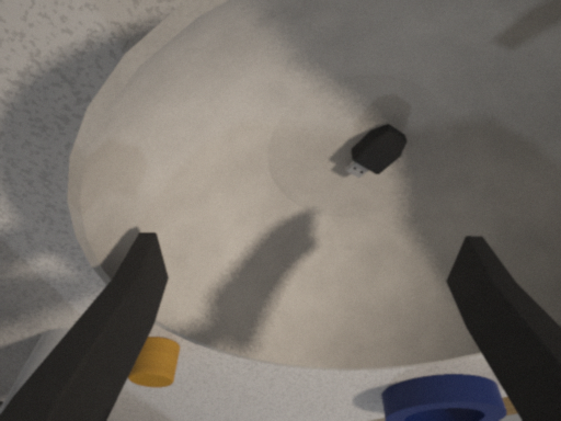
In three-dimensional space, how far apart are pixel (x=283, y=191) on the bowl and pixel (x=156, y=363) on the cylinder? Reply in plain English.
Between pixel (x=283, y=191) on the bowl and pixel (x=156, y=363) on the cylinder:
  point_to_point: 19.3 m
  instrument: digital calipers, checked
That 19.3 m doesn't fit this picture. I'd estimate 19.3 centimetres.
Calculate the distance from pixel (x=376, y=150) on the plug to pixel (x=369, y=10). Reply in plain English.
~5.2 centimetres
